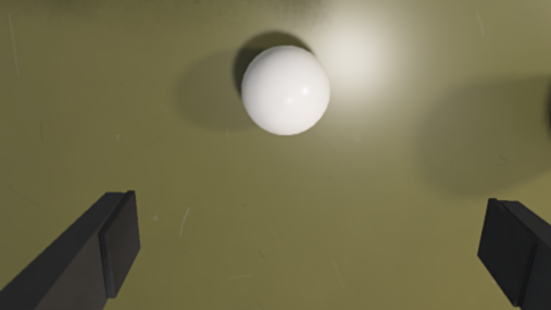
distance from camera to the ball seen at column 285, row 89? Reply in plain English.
Around 27.5 centimeters.
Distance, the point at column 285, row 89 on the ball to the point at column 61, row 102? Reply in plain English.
About 17.1 centimeters, straight-line.
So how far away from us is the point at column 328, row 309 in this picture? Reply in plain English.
I'd estimate 40 centimeters.
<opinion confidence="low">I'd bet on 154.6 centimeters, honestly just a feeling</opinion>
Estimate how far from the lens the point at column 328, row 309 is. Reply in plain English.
Roughly 40 centimeters from the viewpoint.
